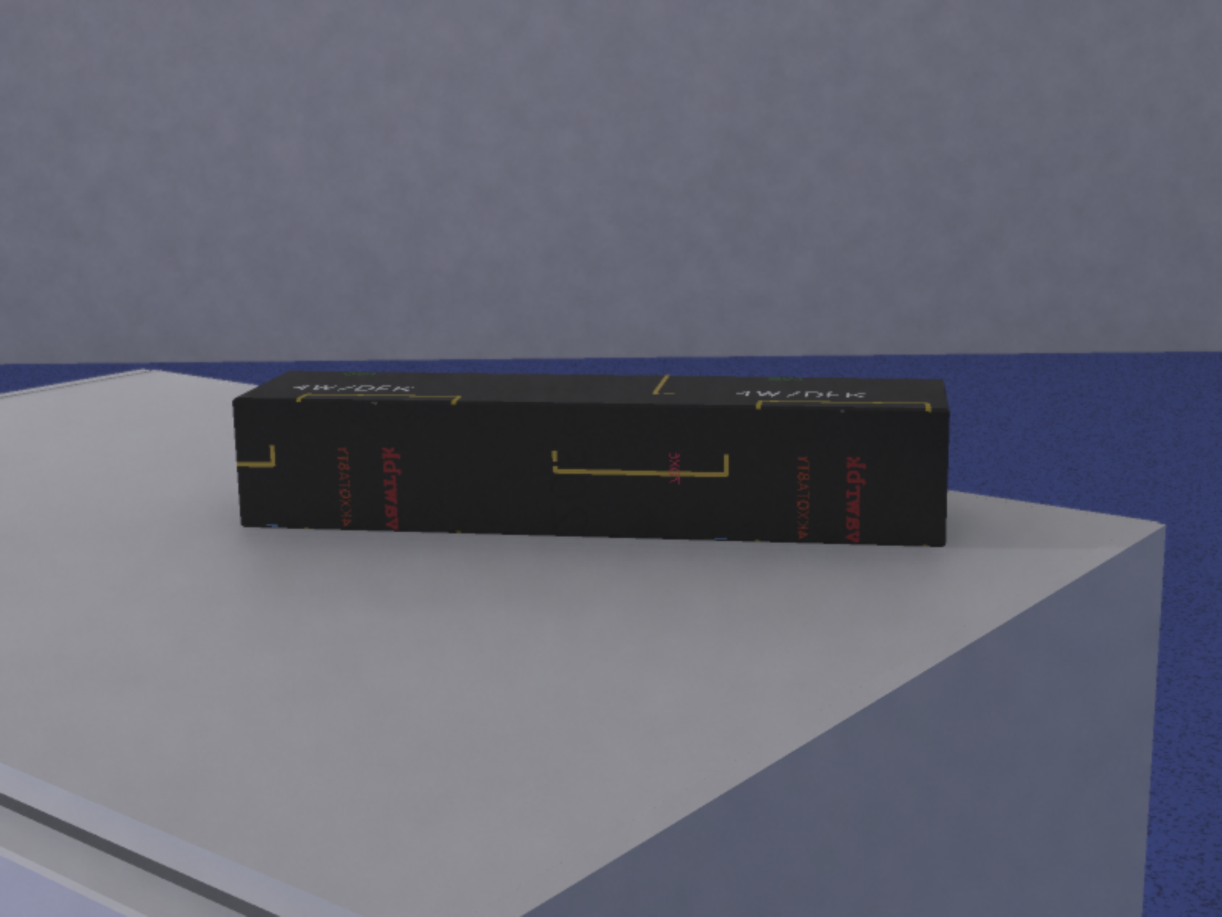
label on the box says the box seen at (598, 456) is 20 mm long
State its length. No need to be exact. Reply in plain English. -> Roughly 20 cm. The 20 mm figure must have the wrong number or unit.
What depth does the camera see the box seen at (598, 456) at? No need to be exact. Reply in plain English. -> About 47 cm from the camera.
